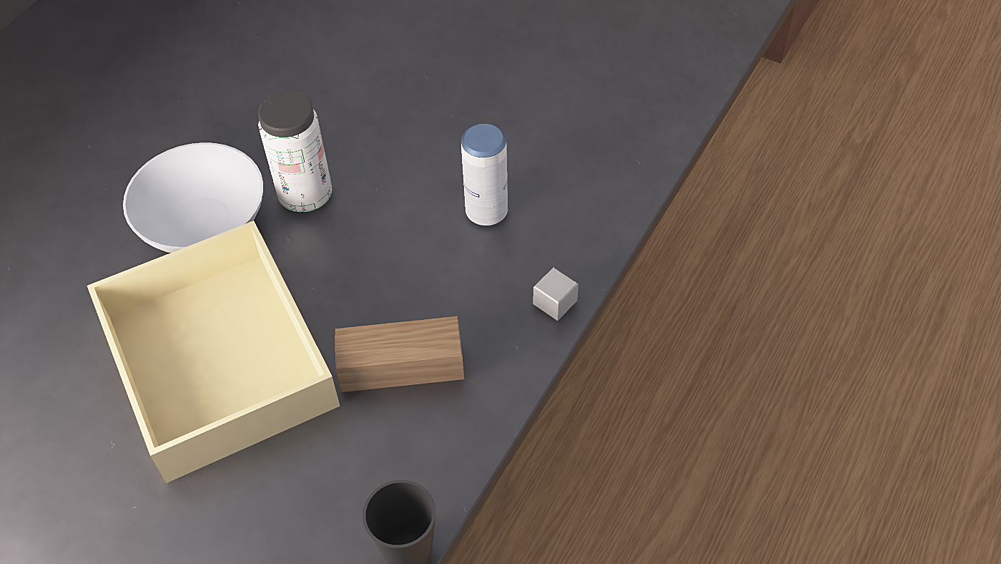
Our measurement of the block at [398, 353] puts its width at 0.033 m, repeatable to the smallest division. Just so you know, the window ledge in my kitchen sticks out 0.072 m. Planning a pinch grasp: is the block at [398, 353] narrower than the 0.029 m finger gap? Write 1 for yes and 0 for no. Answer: 0
